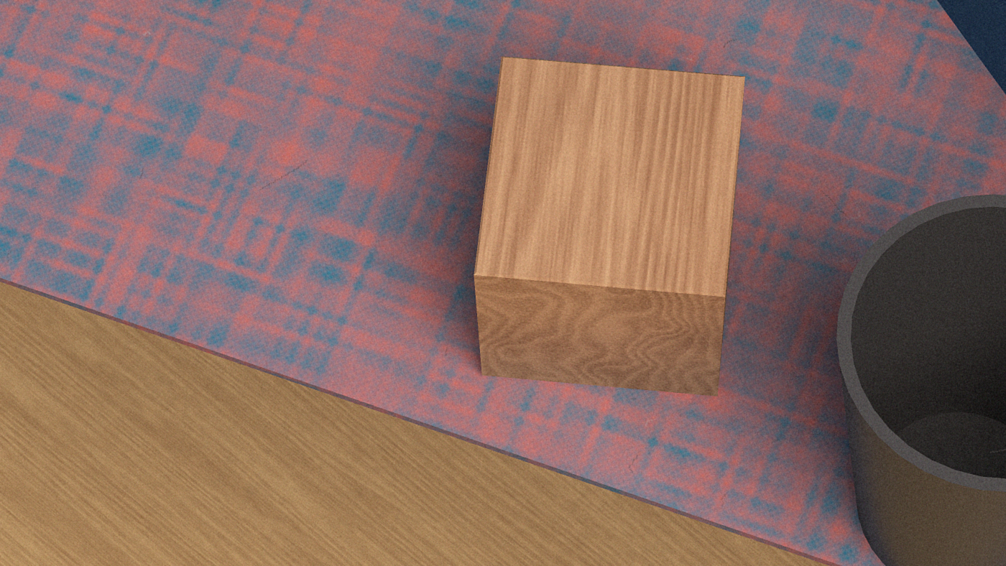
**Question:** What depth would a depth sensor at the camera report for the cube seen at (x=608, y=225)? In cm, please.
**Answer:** roughly 76.6cm

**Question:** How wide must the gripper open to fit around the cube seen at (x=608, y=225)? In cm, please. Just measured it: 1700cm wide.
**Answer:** 1700cm can't be right. It looks like about 5.7cm.

